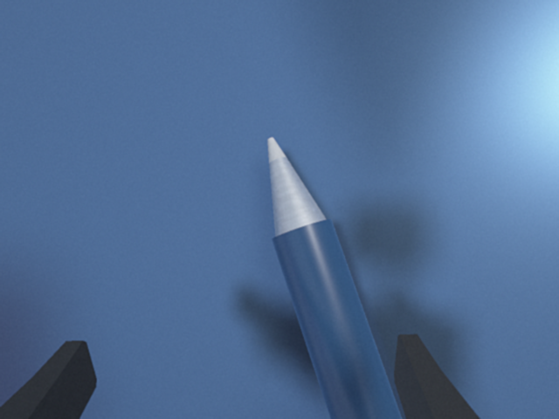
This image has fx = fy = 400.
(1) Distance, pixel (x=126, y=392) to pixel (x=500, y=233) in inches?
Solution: Looks like 4.8 inches.
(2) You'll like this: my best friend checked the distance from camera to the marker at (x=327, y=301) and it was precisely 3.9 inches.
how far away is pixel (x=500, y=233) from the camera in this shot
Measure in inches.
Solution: 4.2 inches from the camera.
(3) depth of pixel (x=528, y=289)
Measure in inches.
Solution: That's 4.1 inches.
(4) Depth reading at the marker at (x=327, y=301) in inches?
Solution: 3.9 inches.
